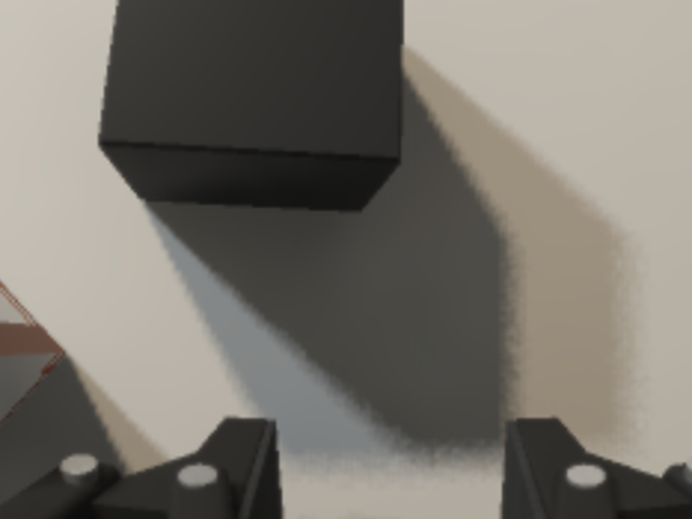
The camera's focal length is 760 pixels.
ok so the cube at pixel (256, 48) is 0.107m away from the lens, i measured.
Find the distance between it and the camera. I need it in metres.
0.107m.

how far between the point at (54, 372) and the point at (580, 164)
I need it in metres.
0.118m.

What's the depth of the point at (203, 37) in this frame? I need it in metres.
0.106m.

